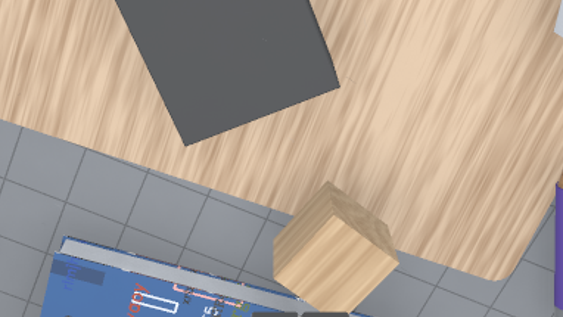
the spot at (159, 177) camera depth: 0.401 metres
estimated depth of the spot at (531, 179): 0.405 metres
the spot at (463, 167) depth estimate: 0.401 metres
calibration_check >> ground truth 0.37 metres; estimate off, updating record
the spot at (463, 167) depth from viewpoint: 0.37 metres
